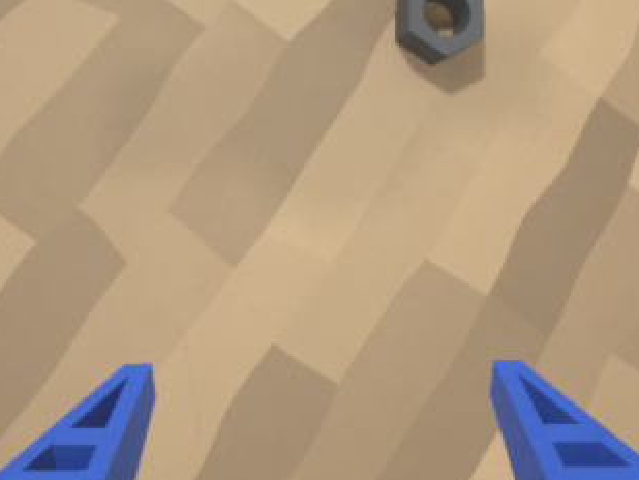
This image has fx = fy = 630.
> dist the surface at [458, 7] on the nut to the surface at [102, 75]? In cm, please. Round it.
12 centimetres
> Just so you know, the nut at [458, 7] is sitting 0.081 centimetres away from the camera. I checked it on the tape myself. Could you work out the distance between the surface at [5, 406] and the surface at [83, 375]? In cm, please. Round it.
2 centimetres
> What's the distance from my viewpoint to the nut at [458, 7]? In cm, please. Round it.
I think there's been a mix-up: it looks like 20 centimetres, not 0.081 centimetres.
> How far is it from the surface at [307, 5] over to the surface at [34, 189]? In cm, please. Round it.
10 centimetres
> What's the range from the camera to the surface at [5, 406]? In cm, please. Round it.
18 centimetres
